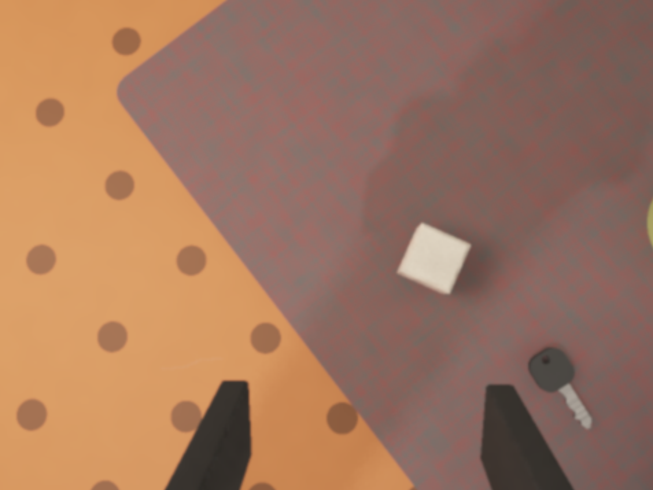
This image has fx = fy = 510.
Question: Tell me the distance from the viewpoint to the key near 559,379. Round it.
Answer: Its depth is about 23 cm.

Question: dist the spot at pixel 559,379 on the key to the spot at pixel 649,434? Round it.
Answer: Around 5 cm.

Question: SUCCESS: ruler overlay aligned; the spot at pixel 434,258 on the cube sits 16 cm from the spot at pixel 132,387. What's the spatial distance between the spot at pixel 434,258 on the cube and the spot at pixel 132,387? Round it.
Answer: It's 16 cm.

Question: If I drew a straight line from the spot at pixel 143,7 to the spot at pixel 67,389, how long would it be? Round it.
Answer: I get 20 cm.

